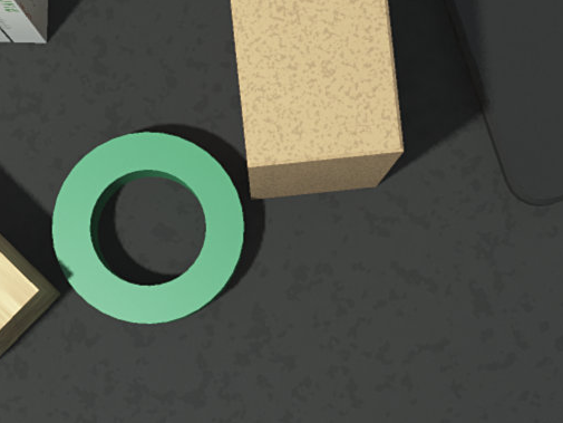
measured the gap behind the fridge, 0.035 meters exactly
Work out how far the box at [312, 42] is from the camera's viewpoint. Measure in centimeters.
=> Looks like 34.5 centimeters.
